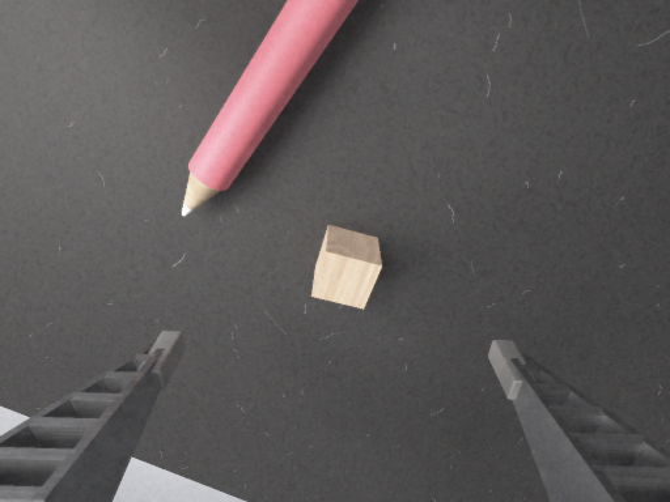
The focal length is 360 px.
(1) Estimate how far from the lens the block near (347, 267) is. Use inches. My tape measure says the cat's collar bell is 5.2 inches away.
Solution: 5.9 inches
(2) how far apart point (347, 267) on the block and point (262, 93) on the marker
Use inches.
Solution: 2.9 inches
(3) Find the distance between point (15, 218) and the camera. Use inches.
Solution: 6.7 inches
